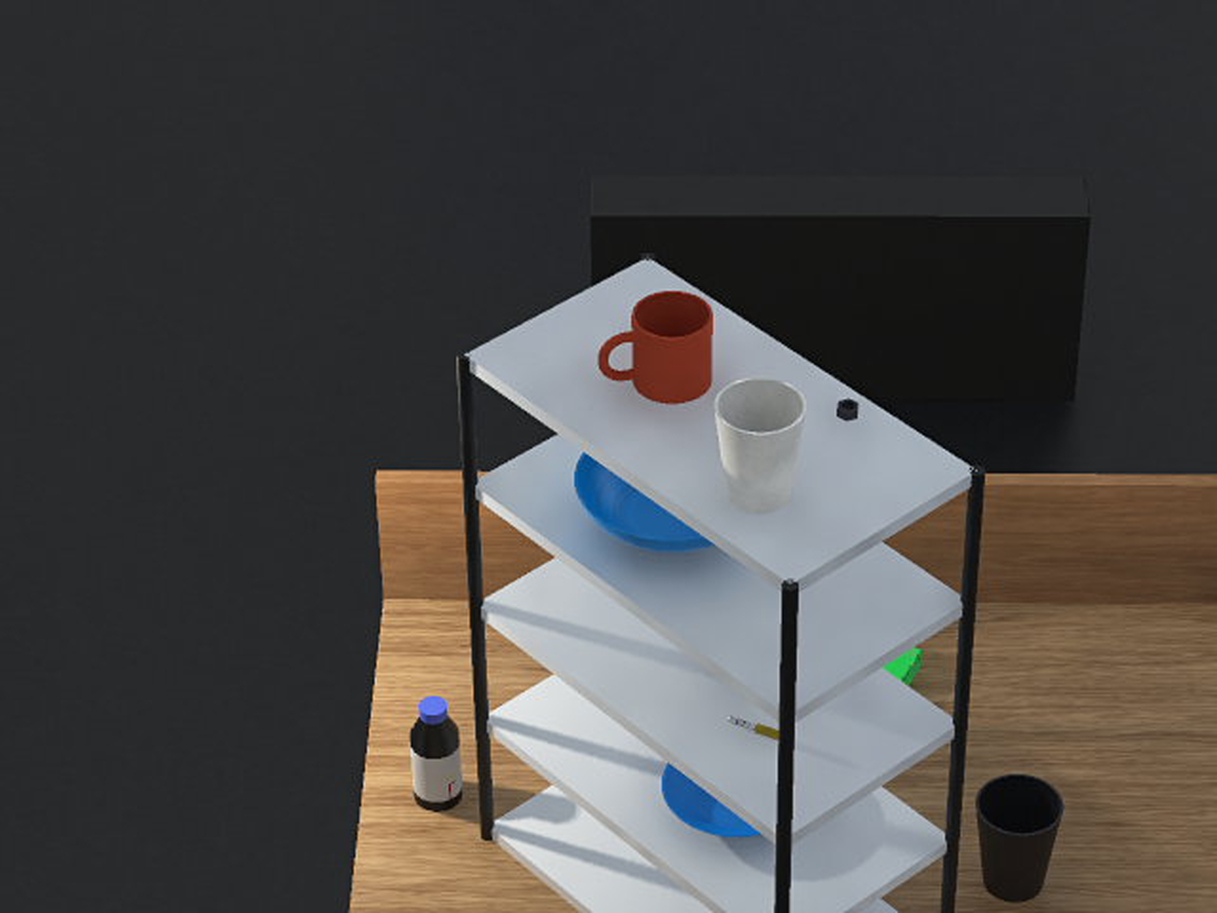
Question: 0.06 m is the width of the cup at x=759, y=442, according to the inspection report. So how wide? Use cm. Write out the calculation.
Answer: True size ≈ 6.0 cm (given)
No estimate is needed, so the answer is 6.0 cm.
